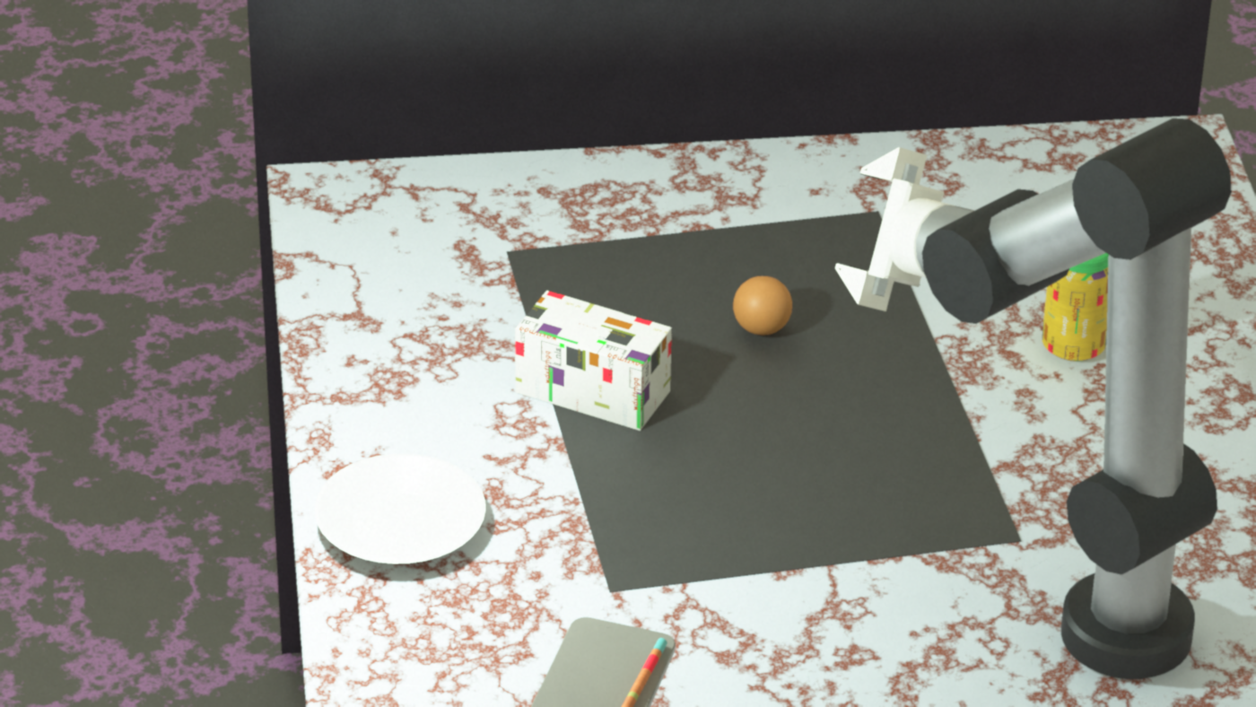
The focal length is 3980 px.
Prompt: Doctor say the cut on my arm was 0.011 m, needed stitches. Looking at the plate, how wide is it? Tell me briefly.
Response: Width-wise, the plate comes in at 0.15 m.

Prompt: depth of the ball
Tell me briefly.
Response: The depth of the ball is 3.8 m.

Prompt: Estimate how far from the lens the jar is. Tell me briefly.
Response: The camera is separated from the jar by 3.77 m.

